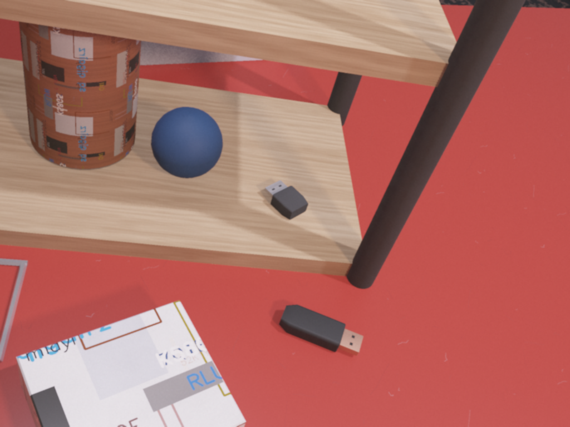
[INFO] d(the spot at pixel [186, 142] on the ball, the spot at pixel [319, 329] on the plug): 13.7 centimetres.
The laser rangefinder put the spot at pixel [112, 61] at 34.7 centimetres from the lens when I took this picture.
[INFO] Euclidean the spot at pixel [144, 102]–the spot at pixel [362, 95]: 19.3 centimetres.
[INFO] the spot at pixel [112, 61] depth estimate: 34.7 centimetres.
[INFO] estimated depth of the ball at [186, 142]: 38.4 centimetres.
